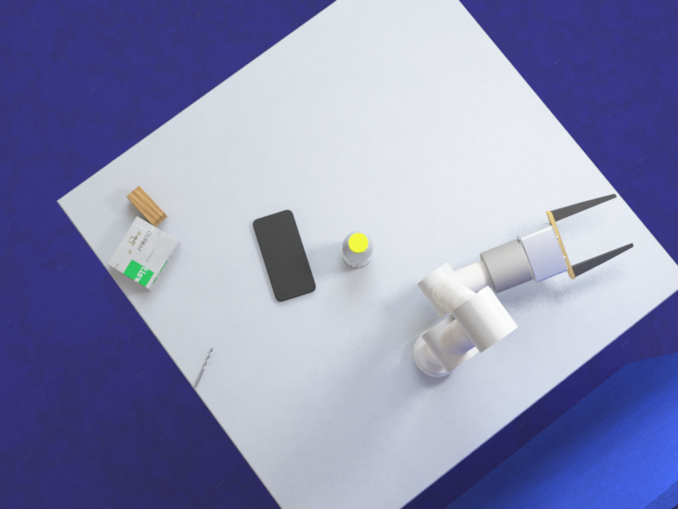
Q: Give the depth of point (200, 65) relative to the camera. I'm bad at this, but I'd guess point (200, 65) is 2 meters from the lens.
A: 2.4 meters.
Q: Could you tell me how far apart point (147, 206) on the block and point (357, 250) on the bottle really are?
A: 0.4 meters.
